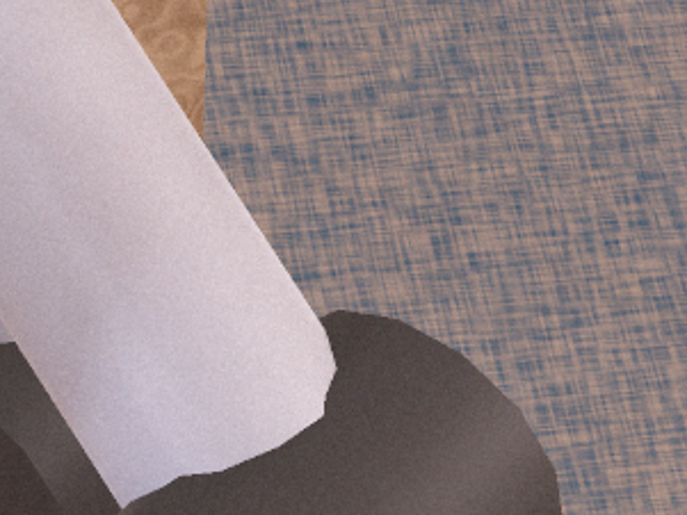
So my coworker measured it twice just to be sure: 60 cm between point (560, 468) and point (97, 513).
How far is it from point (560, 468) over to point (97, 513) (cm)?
60 cm

